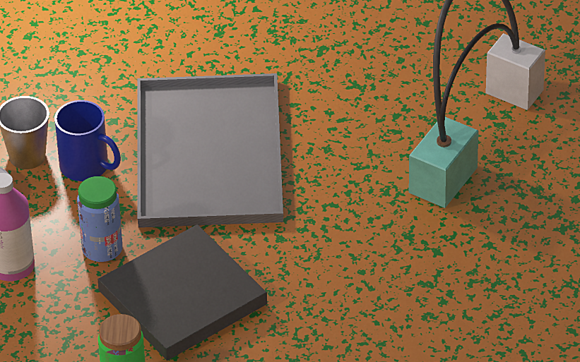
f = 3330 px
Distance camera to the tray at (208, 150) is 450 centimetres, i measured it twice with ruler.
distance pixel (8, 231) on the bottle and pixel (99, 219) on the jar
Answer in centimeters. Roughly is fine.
12 centimetres.
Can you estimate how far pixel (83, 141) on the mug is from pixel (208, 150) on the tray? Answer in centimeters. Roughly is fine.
19 centimetres.
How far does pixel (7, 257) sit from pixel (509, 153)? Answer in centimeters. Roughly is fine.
70 centimetres.
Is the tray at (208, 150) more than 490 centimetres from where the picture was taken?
Nope.
